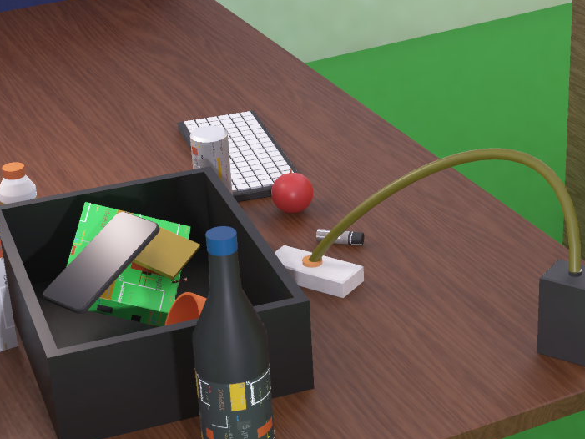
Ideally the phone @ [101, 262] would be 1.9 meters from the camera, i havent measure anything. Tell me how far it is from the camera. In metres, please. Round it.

Roughly 1.8 meters.

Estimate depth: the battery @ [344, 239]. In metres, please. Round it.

Estimated at 2.1 meters.

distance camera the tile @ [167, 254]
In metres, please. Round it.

1.9 meters from the camera.

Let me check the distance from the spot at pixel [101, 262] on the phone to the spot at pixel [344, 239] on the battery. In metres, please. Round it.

Roughly 0.4 meters.

